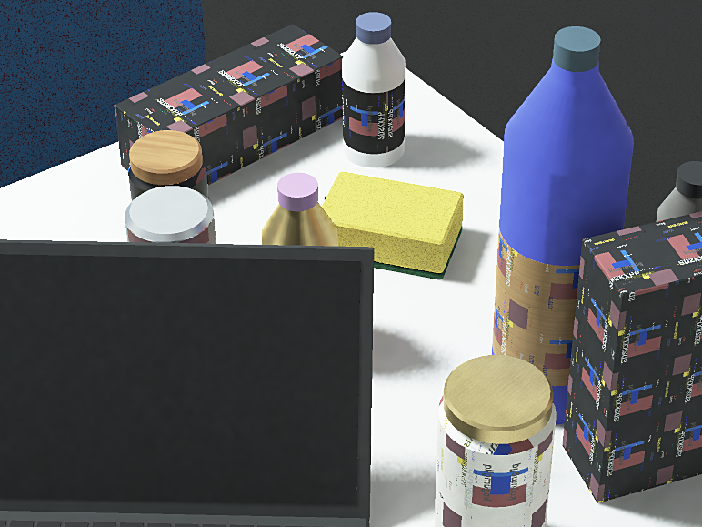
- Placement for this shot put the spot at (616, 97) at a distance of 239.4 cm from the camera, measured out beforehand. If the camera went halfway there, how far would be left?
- 119.7 cm.
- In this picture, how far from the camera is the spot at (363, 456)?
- ~102.5 cm.
